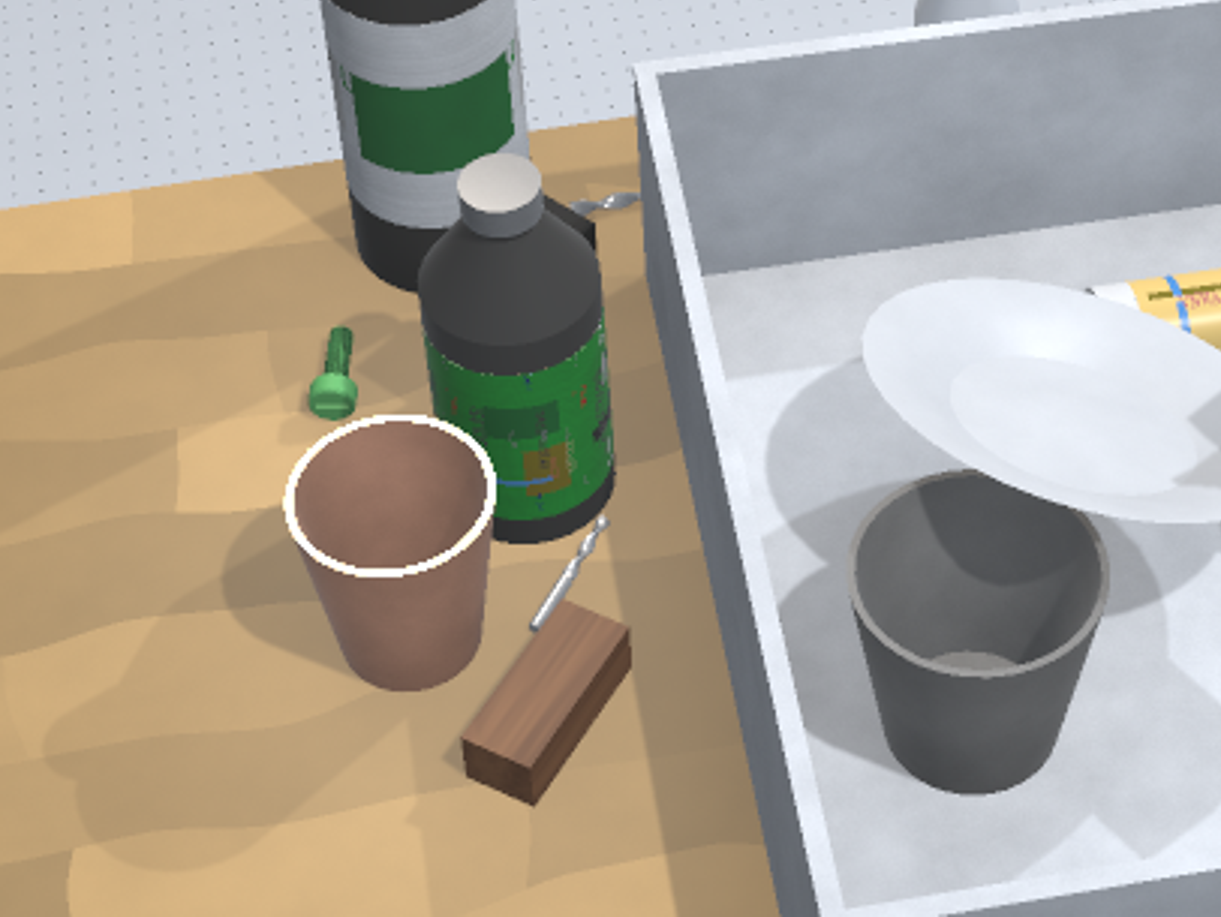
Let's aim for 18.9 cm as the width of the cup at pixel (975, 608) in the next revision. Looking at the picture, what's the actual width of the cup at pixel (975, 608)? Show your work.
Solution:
Depth ≈ 112.9 cm
Edge pixels: (850, 591), (1079, 673)
Size in the image = √((1079 - 850)² + (673 - 591)²) = 243 px
Focal length ≈ 3250 px
Physical size = depth · size in the image / focal length = 112.9 · 243 / 3250 = 8.4 cm
